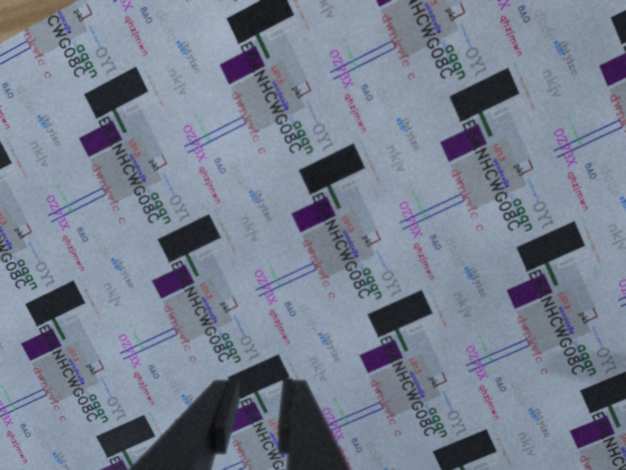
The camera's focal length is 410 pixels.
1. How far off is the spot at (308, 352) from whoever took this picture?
about 13.2cm
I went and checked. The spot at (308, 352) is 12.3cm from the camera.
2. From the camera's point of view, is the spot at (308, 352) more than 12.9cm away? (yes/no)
no
